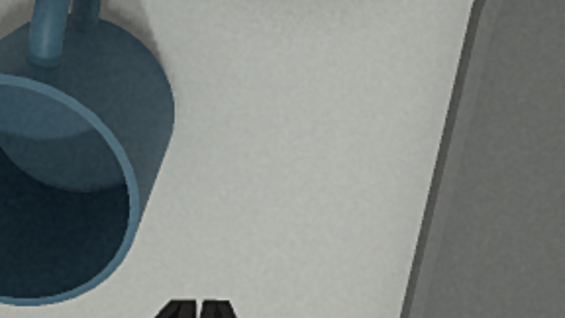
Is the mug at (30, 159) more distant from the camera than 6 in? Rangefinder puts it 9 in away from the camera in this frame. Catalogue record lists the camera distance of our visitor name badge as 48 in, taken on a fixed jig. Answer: Yes.
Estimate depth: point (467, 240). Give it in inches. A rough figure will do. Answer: 10 in.
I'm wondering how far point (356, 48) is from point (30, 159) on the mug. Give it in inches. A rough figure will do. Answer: 5 in.
